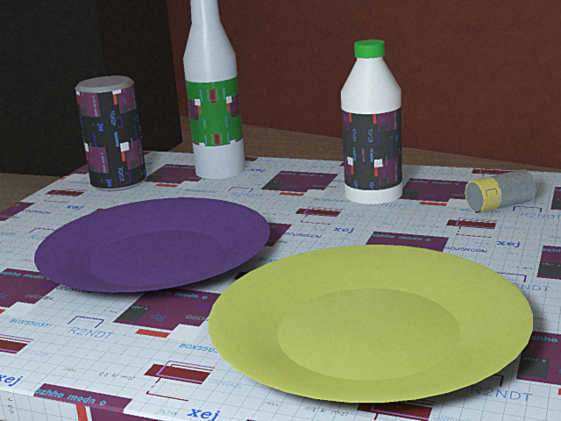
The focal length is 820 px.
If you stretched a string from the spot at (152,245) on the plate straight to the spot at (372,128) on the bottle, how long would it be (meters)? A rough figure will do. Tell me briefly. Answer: The distance is about 0.25 metres.
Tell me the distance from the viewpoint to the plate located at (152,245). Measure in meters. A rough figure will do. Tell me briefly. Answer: 0.78 metres or so.
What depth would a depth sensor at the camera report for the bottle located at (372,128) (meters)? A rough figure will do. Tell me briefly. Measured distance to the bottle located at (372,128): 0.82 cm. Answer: 0.82 cm can't be right. It looks like about 0.82 metres.
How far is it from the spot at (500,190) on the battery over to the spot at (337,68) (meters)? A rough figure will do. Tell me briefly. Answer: It comes to 3.21 metres.
